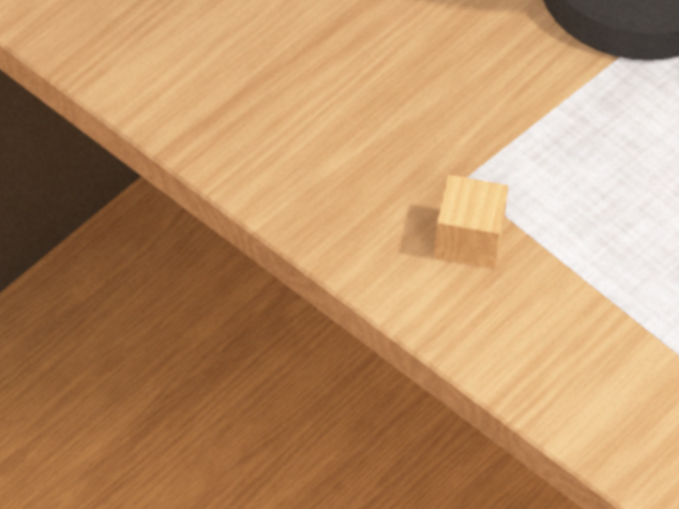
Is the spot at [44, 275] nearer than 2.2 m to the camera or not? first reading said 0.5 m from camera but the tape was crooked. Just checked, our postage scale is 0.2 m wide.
no
